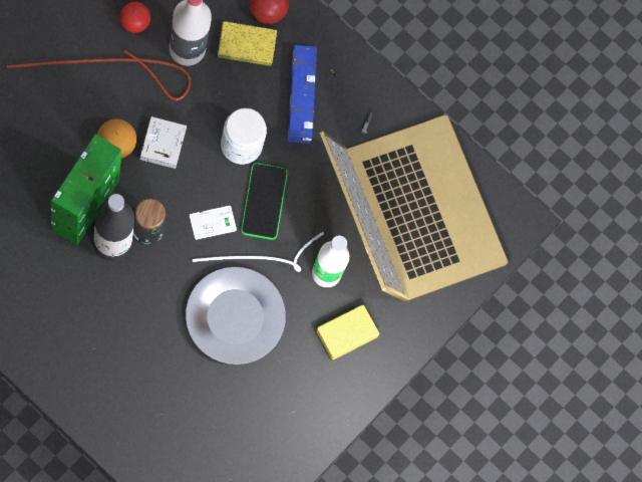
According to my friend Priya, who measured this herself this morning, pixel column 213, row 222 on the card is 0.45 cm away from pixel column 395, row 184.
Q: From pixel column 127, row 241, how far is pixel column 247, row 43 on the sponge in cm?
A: 51 cm.
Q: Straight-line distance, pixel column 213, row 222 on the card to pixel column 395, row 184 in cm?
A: Roughly 38 cm. The 0.45 cm figure must have the wrong number or unit.
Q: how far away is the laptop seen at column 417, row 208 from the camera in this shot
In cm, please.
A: 499 cm.
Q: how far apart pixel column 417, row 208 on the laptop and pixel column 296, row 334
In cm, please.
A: 36 cm.
